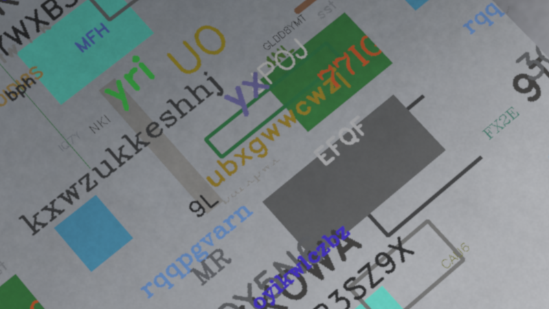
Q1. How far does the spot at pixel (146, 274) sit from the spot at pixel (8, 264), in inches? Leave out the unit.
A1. 1.4

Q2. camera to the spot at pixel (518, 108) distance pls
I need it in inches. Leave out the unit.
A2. 16.6

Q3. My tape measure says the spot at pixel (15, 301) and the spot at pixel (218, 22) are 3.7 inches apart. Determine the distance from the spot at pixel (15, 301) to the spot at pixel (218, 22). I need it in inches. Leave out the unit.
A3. 3.7

